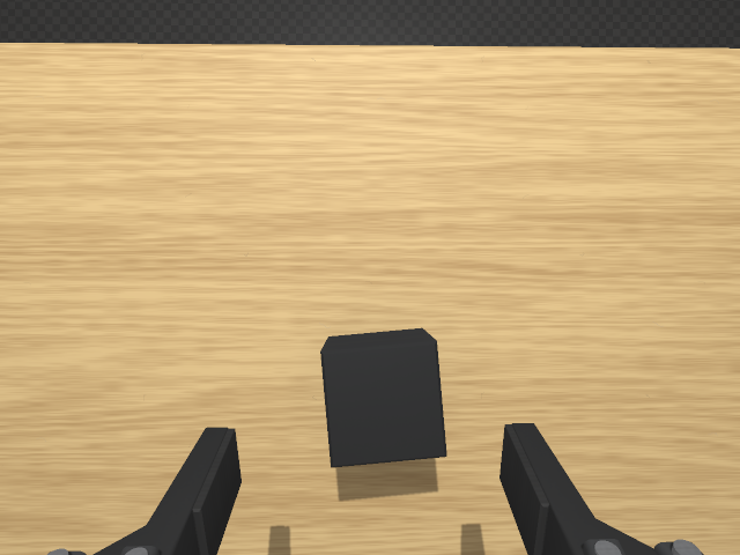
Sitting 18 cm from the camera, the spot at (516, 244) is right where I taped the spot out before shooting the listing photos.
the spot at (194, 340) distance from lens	18 cm
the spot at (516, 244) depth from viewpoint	18 cm
